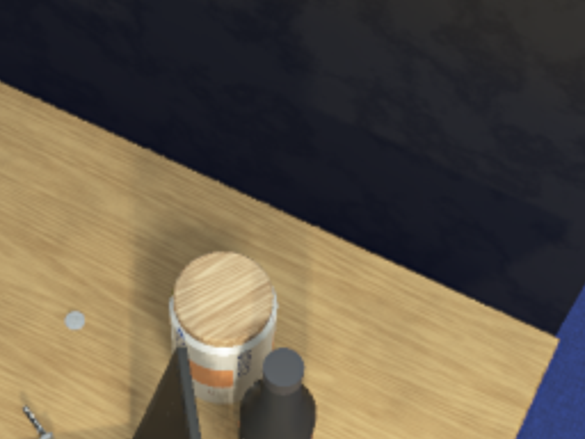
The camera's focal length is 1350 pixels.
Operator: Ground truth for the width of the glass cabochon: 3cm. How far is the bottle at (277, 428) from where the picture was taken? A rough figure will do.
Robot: 102cm.
